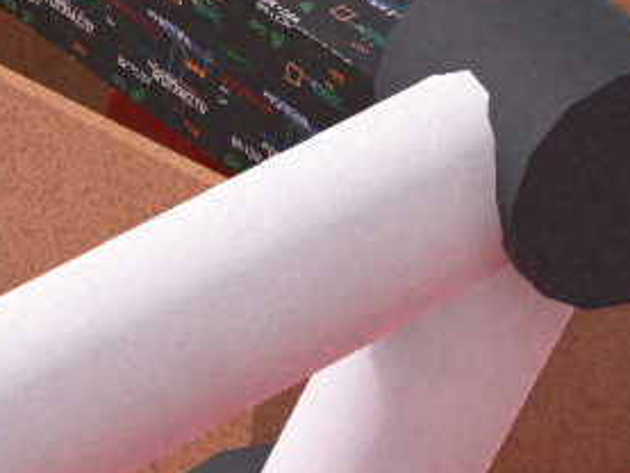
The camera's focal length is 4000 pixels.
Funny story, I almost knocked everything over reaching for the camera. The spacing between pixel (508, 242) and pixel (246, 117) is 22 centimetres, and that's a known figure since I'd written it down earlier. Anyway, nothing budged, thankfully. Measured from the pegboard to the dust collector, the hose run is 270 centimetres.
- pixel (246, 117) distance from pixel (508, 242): 22 centimetres.
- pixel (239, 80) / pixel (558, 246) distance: 22 centimetres.
